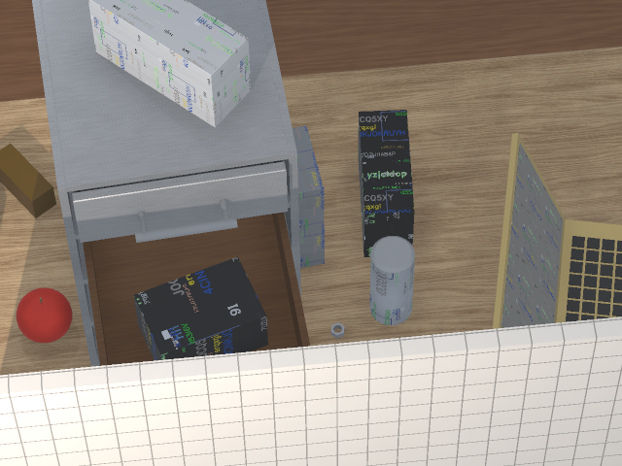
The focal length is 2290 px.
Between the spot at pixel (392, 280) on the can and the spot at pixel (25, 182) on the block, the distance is 0.51 metres.
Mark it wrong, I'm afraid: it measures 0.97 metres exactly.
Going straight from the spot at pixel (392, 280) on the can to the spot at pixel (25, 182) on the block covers 0.97 metres.
